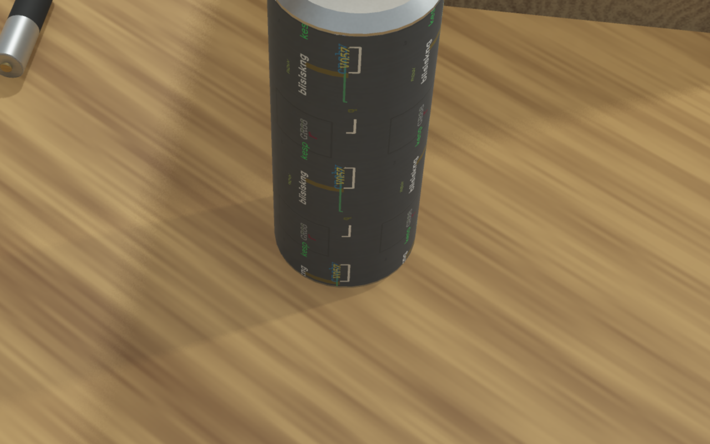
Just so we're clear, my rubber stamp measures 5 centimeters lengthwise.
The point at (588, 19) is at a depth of 54 centimeters.
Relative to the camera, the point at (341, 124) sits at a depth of 37 centimeters.
